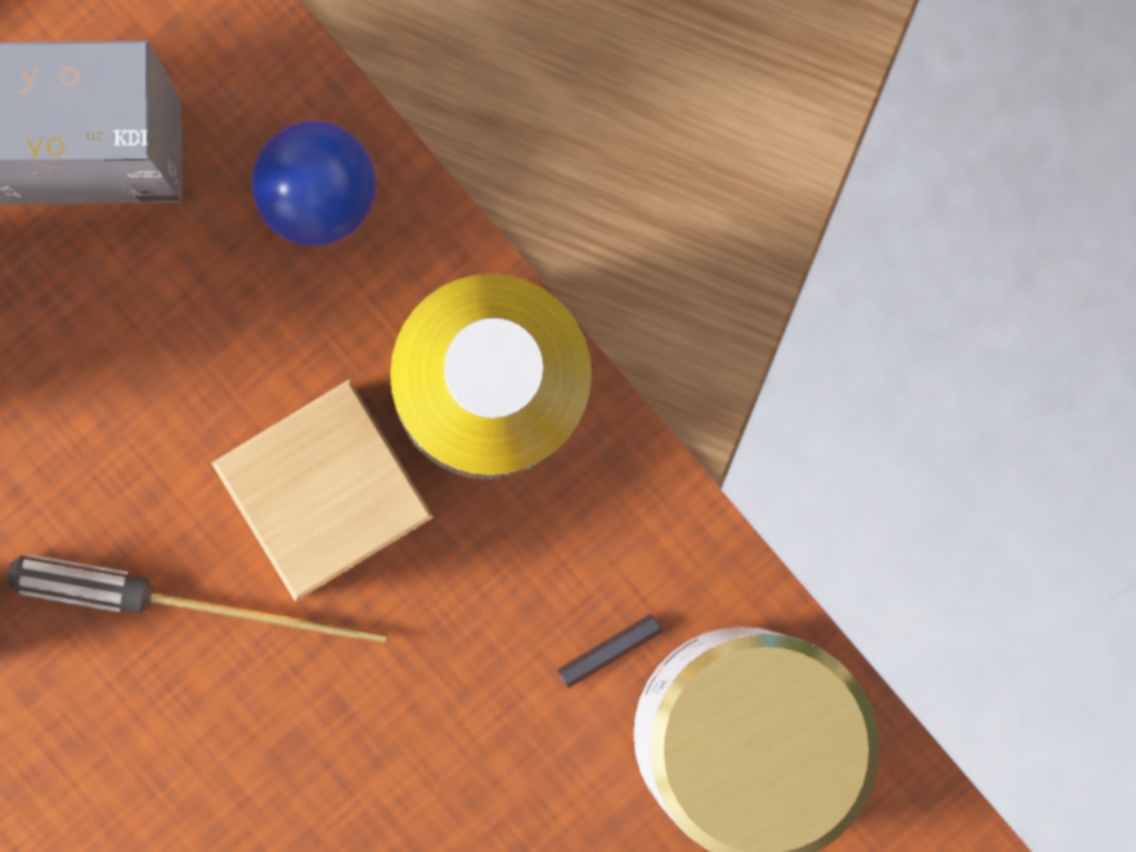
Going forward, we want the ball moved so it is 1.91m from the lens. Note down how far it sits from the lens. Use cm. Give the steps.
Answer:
Real size ≈ 4.2 cm
Endpoints: (252, 183), (375, 183)
Size in pixels = 375 − 252 = 123 px
Focal length ≈ 4220 px
Depth = focal length × real size ÷ size in pixels = 4220 × 4.2 ÷ 123 = 144.1 cm
